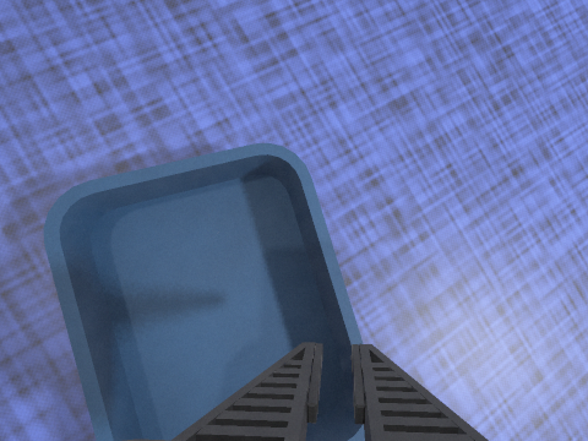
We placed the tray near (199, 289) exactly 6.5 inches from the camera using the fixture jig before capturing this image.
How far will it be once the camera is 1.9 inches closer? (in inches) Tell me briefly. That comes to 4.6 inches.
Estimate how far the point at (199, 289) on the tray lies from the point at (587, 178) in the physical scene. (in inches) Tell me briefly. I get 8.5 inches.
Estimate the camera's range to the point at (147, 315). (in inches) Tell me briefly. That's 6.3 inches.
